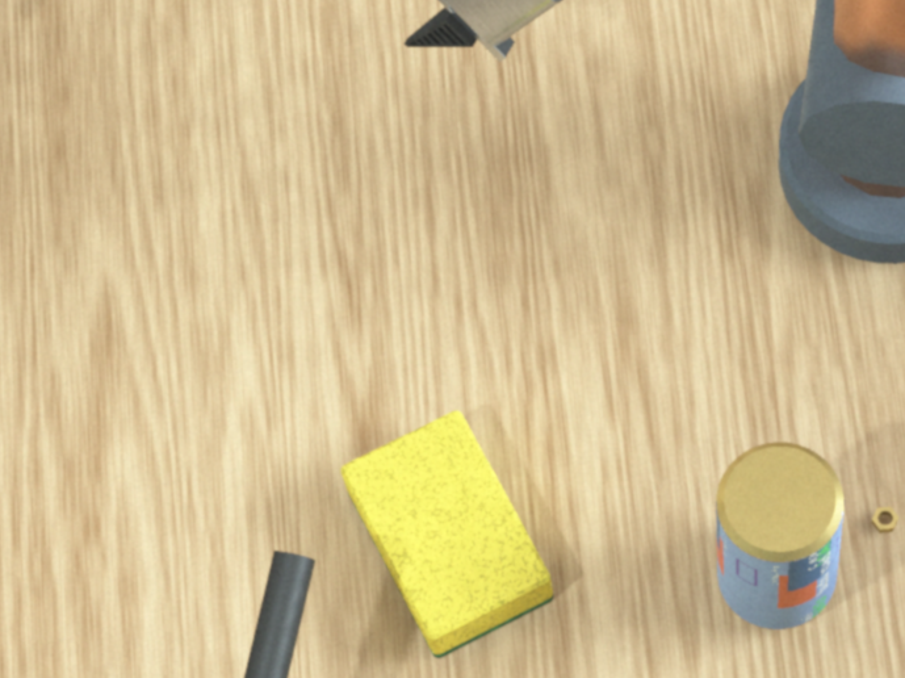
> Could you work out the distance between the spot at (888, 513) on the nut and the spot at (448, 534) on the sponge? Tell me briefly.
Just about 0.24 metres.
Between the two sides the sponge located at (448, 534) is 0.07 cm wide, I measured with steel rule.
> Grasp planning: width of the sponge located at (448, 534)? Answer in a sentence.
It looks closer to 0.07 metres, so I'd double-check that 0.07 cm.
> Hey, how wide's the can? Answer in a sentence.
I'd estimate 0.06 metres.
